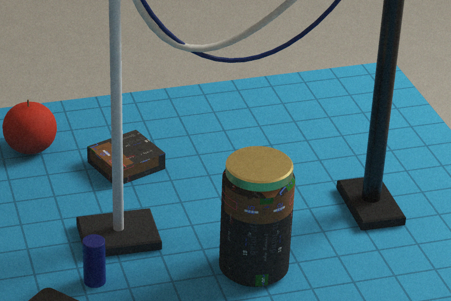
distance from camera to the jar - 1.4 m
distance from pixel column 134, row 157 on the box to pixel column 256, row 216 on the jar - 0.3 m
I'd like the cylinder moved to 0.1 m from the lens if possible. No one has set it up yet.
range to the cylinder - 1.5 m
